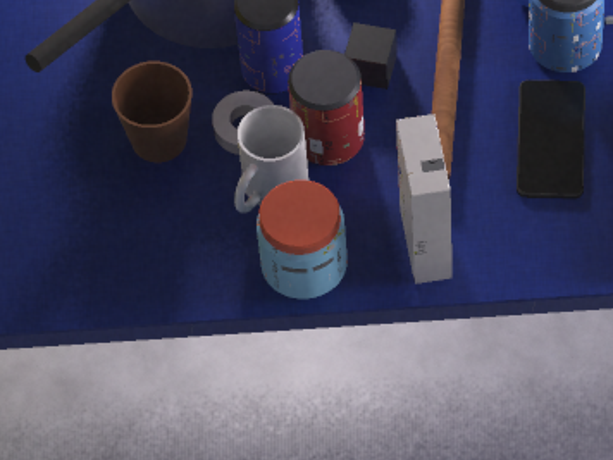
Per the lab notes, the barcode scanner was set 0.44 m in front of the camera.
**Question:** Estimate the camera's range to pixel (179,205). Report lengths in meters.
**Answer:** approx. 3.16 m

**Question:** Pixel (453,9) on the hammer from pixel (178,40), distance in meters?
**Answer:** approx. 0.29 m

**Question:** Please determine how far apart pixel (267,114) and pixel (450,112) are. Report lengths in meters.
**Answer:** approx. 0.2 m

